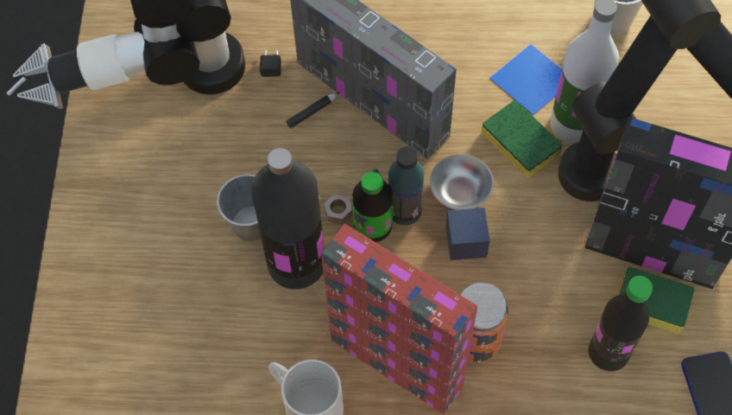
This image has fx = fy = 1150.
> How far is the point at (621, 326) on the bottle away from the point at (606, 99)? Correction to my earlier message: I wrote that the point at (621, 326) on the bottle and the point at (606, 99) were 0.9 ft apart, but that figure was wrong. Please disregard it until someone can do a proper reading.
Approximately 1 ft.
